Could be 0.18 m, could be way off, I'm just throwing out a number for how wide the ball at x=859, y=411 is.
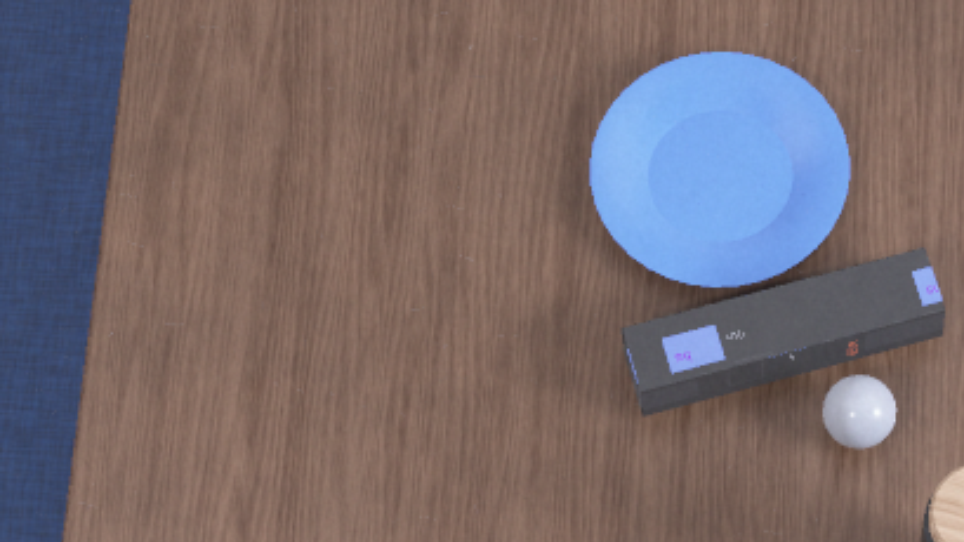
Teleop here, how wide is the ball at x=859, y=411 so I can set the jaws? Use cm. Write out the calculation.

Depth ≈ 168.4 cm
Edge pixels: (823, 411), (894, 411)
Size in the image = 894 - 823 = 71 px
Focal length ≈ 2920 px
Actual size = depth · size in the image / focal length = 168.4 · 71 / 2920 = 4.1 cm
